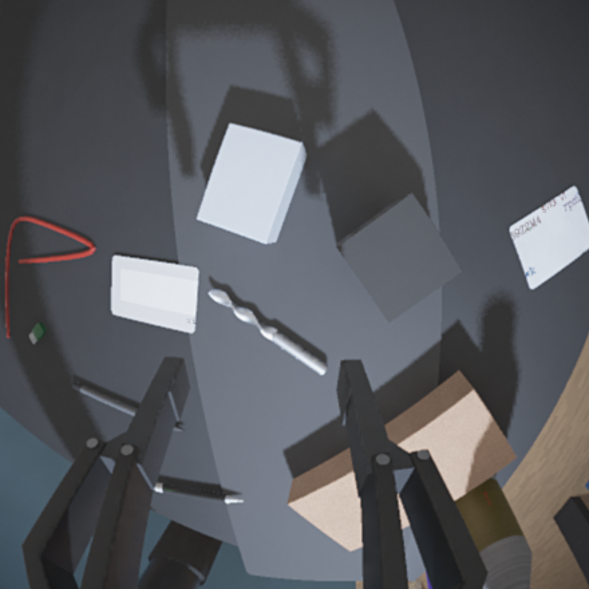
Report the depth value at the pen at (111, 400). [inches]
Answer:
The pen at (111, 400) sits about 10.9 in away.
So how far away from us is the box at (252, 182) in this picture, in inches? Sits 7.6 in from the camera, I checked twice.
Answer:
According to the information above, 7.6 in.
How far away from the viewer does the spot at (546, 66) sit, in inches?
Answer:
6.8 in from the camera.
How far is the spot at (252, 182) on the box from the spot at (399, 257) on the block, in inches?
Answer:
It comes to 4 in.
